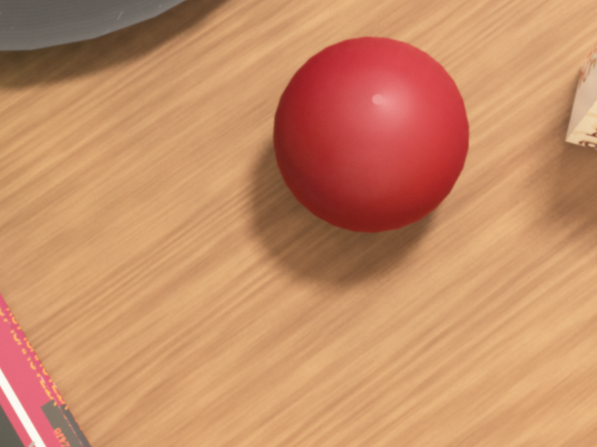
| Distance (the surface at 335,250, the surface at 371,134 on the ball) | 59mm |
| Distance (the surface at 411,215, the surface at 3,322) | 122mm |
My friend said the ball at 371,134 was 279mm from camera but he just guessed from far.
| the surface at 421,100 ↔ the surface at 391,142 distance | 14mm |
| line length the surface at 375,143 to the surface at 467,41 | 84mm |
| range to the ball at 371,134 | 274mm |
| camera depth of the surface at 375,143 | 274mm |
